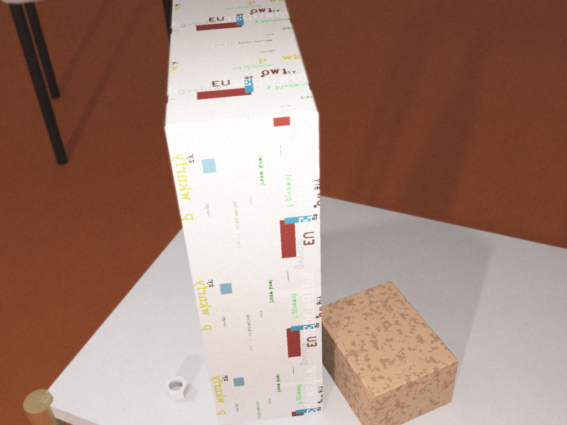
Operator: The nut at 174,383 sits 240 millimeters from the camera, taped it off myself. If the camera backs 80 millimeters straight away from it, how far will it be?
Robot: That would be 320 millimeters.
